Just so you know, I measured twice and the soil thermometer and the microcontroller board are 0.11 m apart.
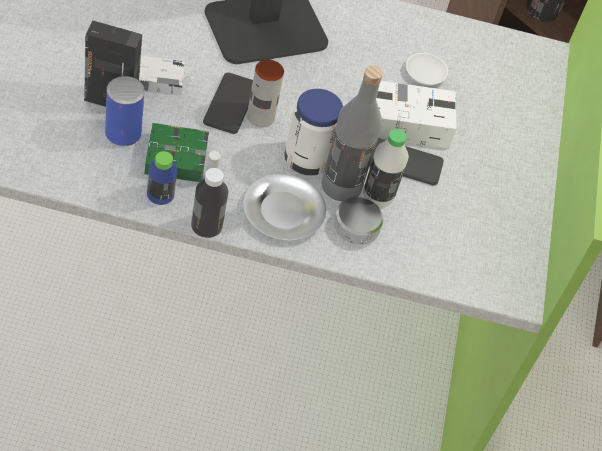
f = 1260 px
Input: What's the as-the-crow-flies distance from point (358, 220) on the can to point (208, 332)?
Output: 0.9 m
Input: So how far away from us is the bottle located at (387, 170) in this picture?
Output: 2.2 m
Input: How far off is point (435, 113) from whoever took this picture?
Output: 2.4 m
